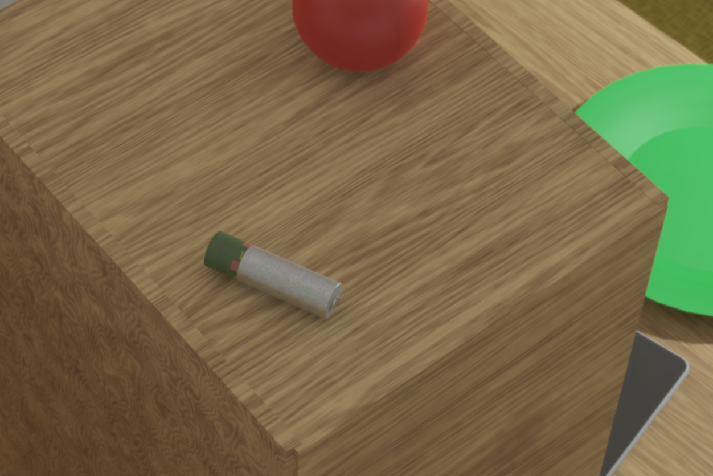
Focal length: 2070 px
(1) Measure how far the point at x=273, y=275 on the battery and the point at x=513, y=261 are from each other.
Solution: ~4.7 in
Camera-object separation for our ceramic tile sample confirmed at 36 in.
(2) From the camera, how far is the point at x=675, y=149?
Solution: ~66.2 in
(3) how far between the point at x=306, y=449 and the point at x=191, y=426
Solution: ~4.2 in
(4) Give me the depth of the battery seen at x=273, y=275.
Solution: ~38.2 in
